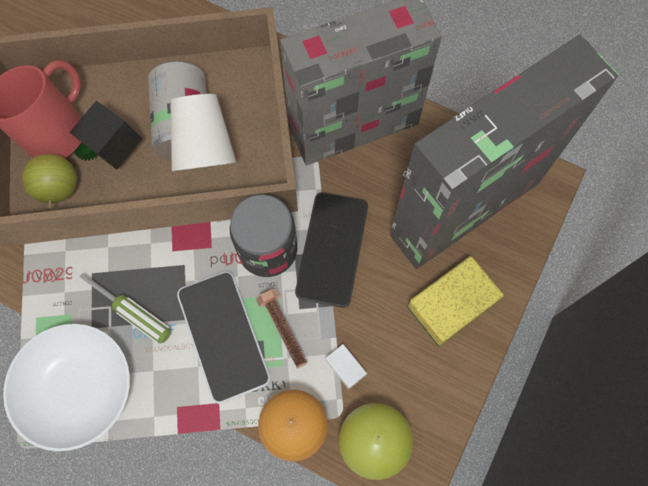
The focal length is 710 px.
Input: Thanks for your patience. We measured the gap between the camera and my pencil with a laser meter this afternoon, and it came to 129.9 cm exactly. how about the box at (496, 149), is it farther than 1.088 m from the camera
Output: No.
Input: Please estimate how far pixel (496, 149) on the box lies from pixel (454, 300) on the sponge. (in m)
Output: ~0.248 m.
